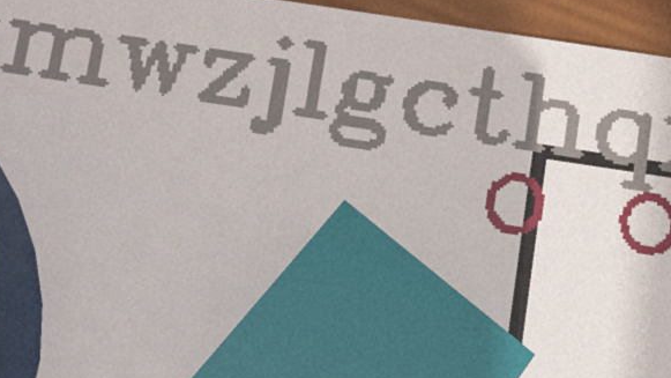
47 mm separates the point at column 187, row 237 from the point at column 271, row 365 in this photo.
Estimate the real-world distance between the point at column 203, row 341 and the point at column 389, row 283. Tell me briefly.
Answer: 46 mm
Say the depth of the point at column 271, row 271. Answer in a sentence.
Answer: The camera is 302 mm from the point at column 271, row 271.
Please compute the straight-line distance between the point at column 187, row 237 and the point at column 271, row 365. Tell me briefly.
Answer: Straight line: 47 mm.
